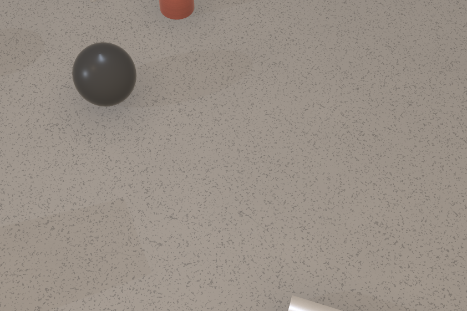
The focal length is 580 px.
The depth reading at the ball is 49 cm.
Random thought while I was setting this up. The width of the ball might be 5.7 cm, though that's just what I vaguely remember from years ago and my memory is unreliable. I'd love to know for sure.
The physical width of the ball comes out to 5.5 cm.
